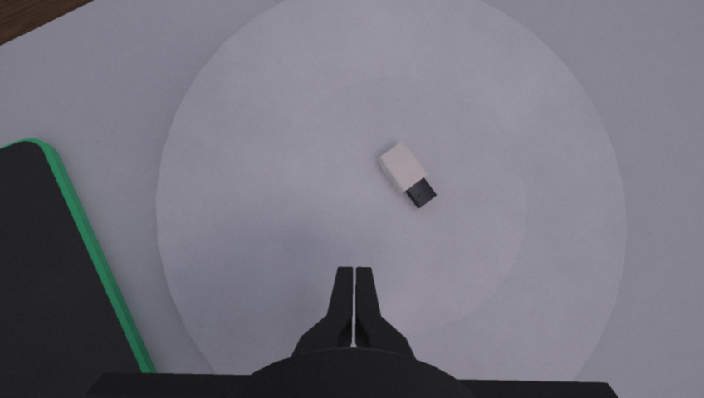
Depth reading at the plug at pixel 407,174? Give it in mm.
approximately 168 mm

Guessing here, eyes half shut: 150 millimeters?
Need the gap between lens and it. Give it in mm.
approximately 168 mm

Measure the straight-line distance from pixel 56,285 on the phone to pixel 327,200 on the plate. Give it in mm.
approximately 129 mm

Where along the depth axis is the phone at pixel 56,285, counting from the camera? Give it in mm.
approximately 143 mm

